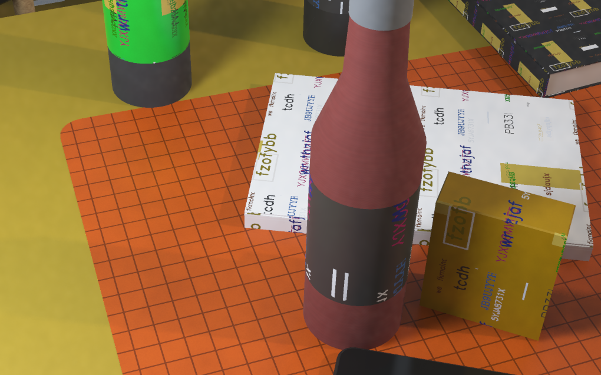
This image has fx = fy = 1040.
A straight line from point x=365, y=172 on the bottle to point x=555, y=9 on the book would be 39.8 centimeters long.
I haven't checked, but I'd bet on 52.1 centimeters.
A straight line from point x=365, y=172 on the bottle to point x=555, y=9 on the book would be 39.8 centimeters long.
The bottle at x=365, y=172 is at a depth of 51.4 centimeters.
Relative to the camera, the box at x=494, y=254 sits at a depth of 58.5 centimeters.
